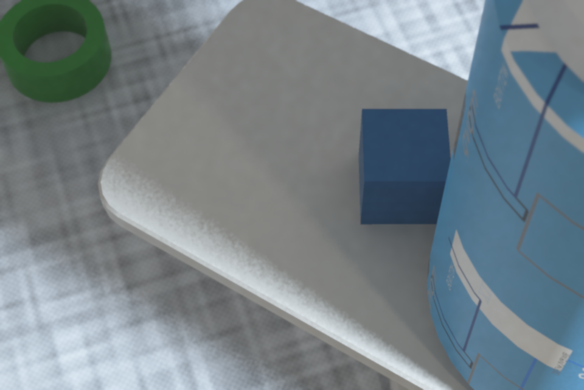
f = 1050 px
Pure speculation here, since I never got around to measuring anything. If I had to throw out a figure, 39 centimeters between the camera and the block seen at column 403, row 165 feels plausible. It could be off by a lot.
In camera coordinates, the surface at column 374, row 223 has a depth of 31.6 centimeters.
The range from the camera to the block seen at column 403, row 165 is 29.7 centimeters.
